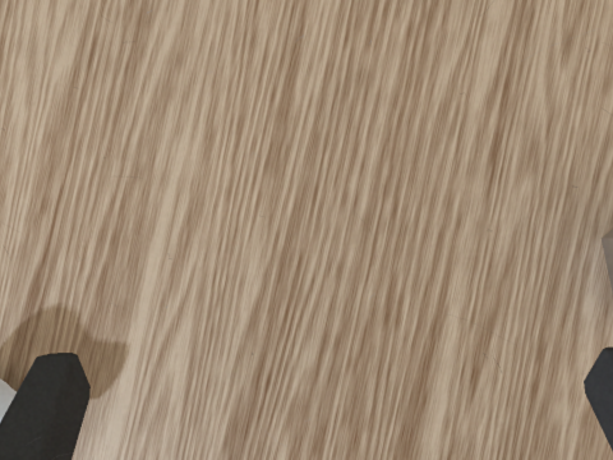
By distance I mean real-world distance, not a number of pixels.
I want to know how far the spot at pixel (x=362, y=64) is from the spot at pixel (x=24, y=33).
Approximately 4.5 inches.
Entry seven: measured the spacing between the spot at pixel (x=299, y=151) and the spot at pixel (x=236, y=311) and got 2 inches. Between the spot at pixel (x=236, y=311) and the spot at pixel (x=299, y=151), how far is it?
2 inches.
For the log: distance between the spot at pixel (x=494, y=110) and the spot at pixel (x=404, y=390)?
Approximately 3.3 inches.
